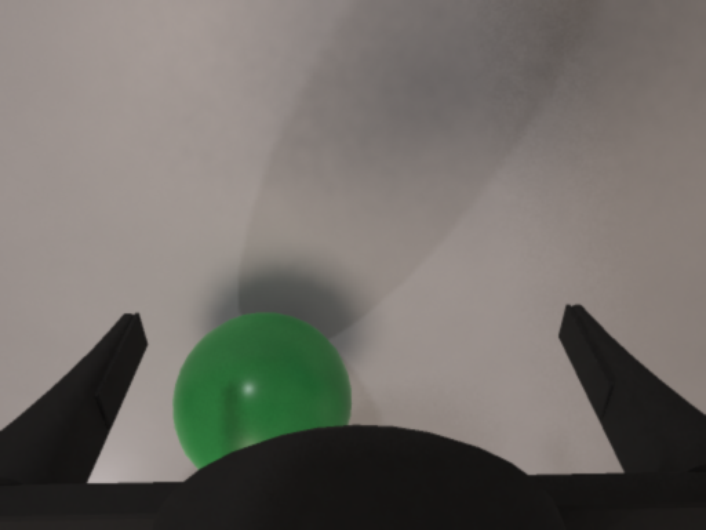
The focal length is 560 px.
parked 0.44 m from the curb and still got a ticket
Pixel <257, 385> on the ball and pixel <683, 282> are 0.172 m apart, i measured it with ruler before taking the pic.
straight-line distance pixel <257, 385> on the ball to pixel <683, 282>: 0.172 m
